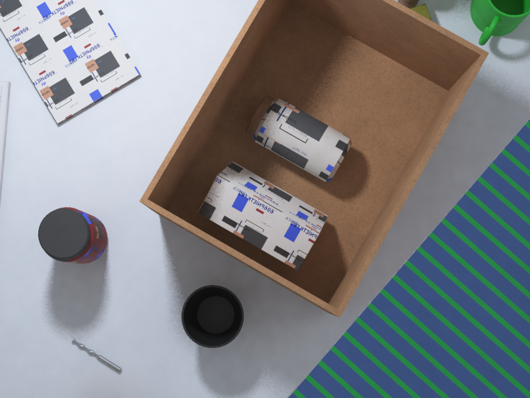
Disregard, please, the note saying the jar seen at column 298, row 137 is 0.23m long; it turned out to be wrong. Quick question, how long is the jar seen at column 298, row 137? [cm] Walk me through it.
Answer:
Distance ≈ 133.1 cm
Edges: (254, 112), (341, 162)
Size in pixels = √((341 - 254)² + (162 - 112)²) = 100 px
Focal length ≈ 910 px
True size = distance × size in pixels / focal length = 133.1 × 100 / 910 = 14.6 cm
